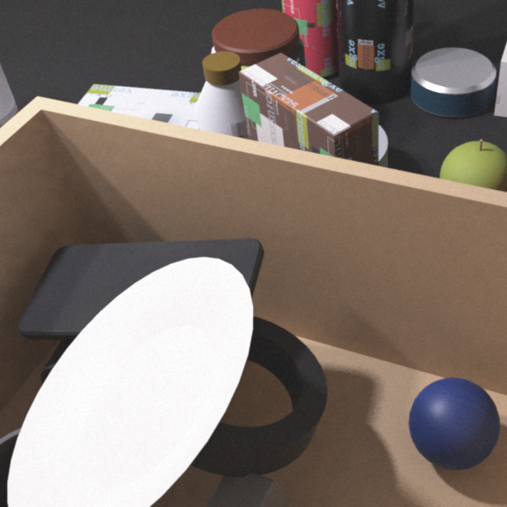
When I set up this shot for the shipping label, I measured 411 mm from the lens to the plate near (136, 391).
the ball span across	55 mm
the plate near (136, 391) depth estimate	411 mm
